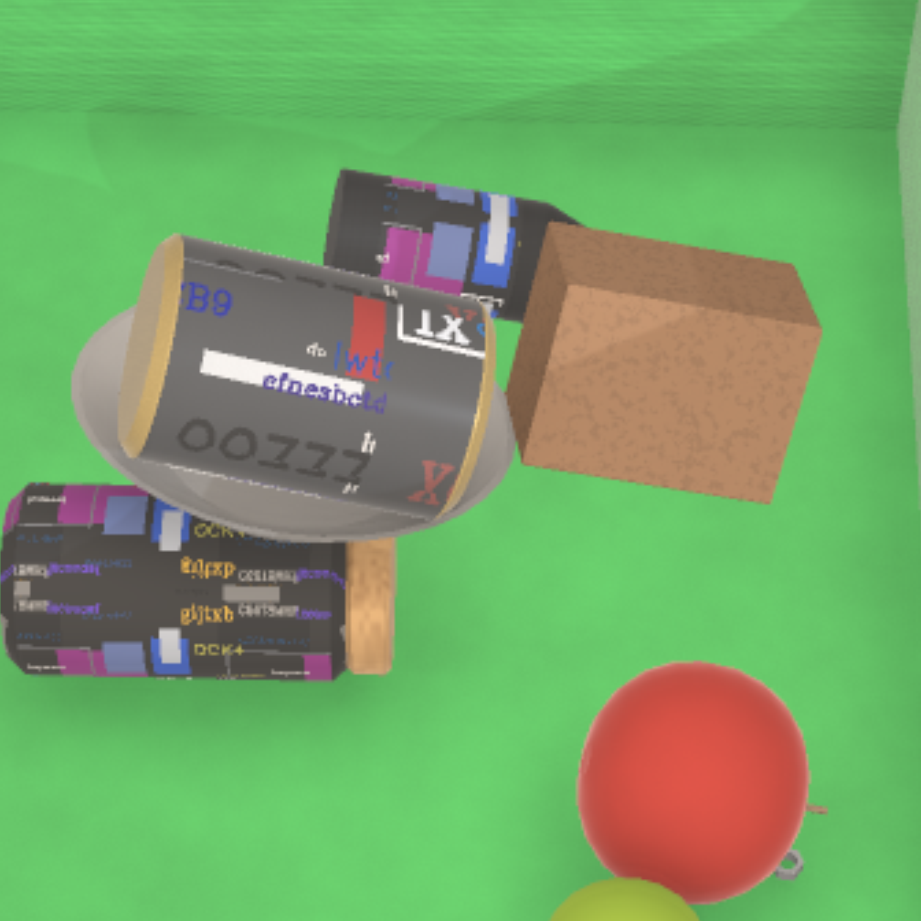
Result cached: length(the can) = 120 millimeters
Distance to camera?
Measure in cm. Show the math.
Actual span = 12.0 cm, as given
Edge pixels: (128, 340), (487, 420)
Apparent span = sqrt((487 - 128)^2 + (420 - 340)^2) = 368 px
Focal length: about 3380 px
Depth = focal length * actual span / apparent span = 3380 * 12.0 / 368 = 110.2 cm
